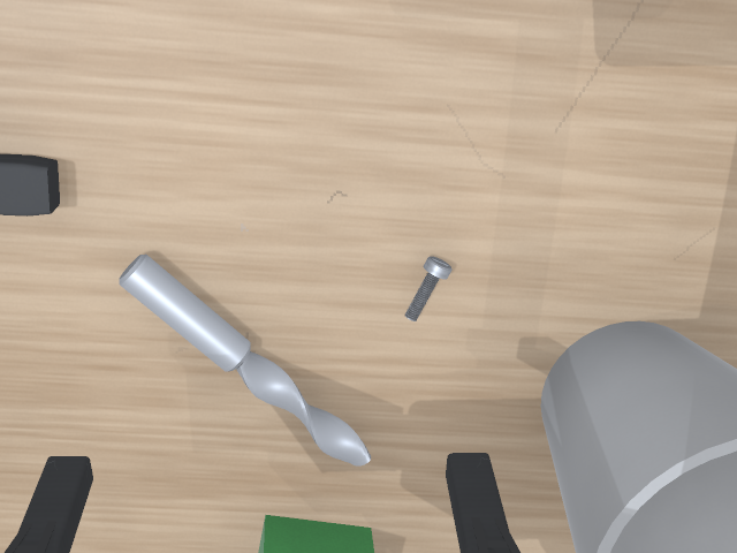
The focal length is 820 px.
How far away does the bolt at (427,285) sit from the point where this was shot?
around 23.2cm

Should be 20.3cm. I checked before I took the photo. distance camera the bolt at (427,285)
20.3cm

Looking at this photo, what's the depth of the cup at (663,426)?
around 16.4cm

